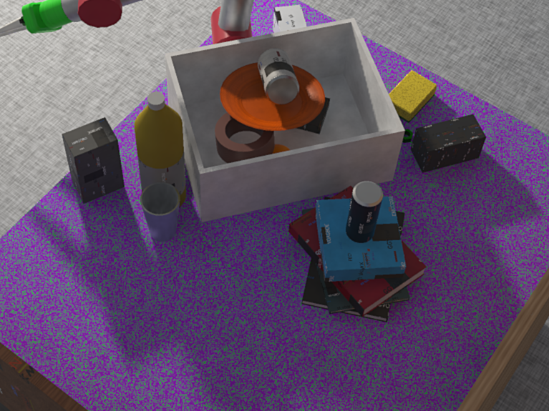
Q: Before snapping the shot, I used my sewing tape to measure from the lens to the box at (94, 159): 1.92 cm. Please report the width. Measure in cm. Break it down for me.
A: 1.92 cm can't be right, so I'll go by the picture.
Depth ≈ 191.6 cm
Edges: (69, 169), (119, 150)
Size in pixels = √((119 − 69)² + (169 − 150)²) = 53 px
Focal length ≈ 1000 px
Physical size = depth × size in pixels ÷ focal length = 191.6 × 53 ÷ 1000 = 10.2 cm
